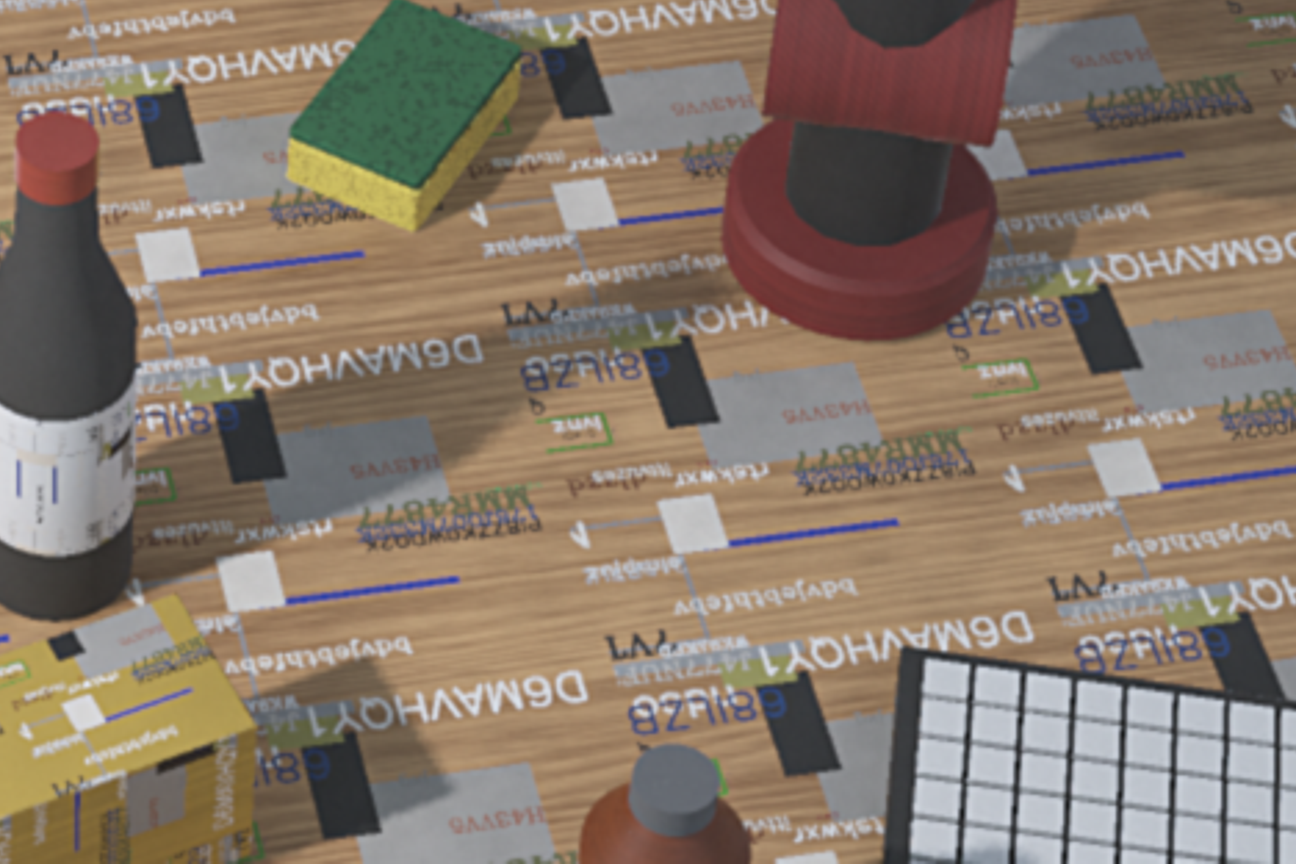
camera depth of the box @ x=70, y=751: 178 cm
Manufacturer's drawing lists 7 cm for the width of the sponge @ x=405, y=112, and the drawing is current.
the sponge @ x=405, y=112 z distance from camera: 216 cm
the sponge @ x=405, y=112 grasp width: 7 cm
